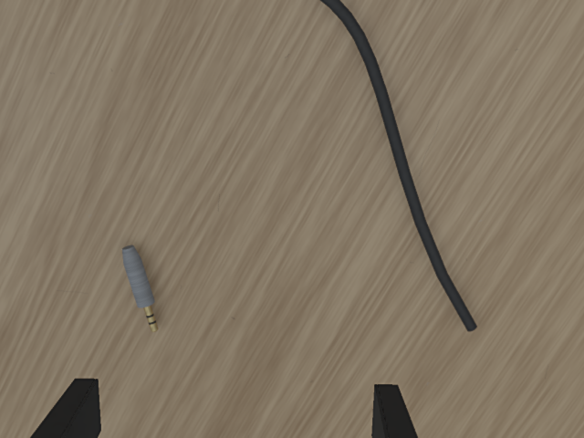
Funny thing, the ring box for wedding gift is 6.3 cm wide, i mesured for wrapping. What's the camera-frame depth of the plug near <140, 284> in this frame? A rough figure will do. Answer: 32 cm
